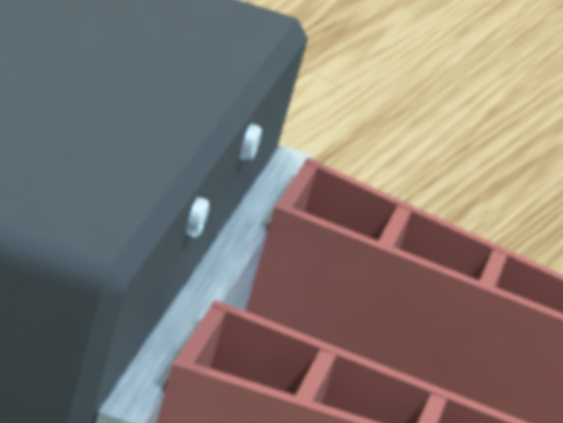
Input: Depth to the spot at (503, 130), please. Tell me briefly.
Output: About 110.5 cm.
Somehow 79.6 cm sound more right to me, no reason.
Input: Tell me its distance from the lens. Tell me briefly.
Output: 110.5 cm, roughly.
